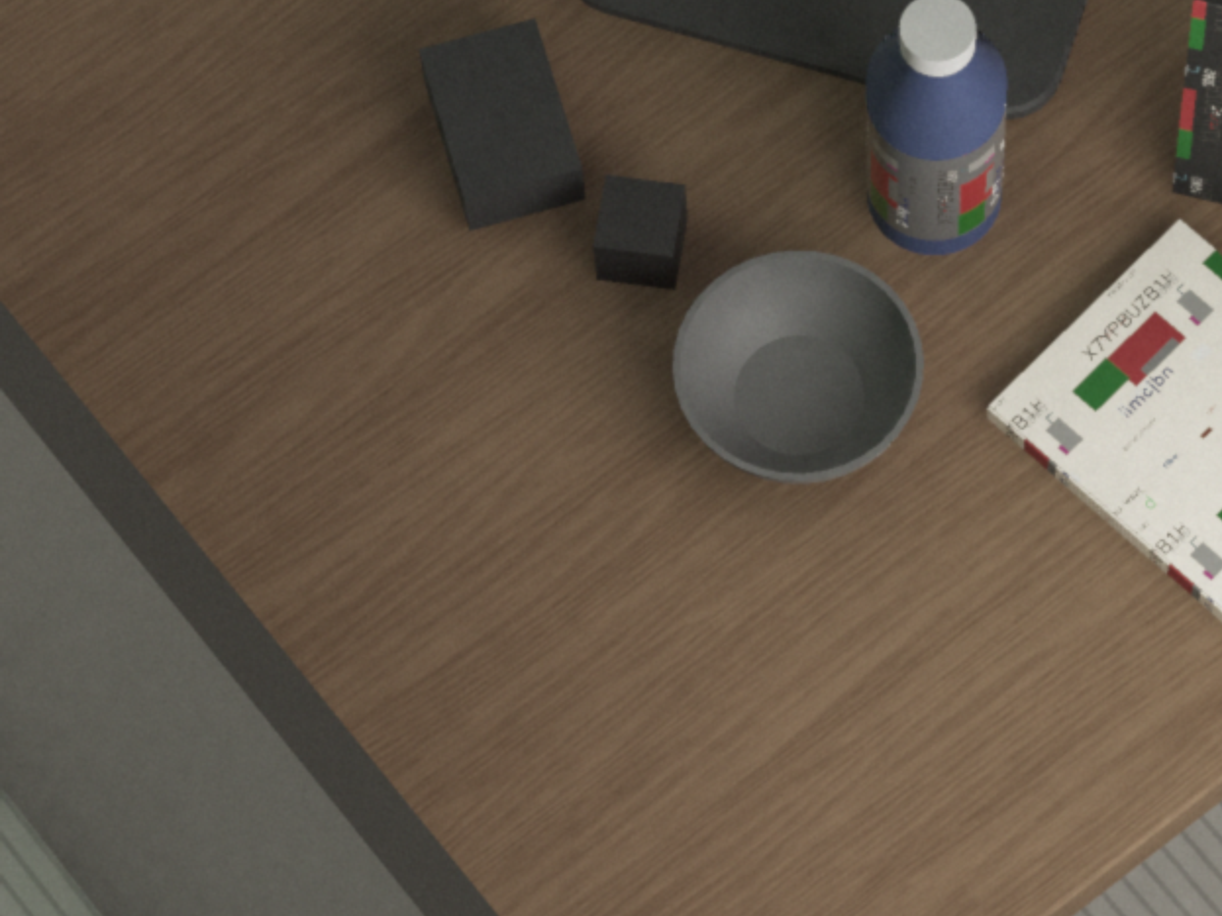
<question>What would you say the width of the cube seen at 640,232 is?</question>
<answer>About 4 centimeters</answer>
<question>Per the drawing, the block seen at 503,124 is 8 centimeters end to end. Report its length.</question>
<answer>8 centimeters</answer>
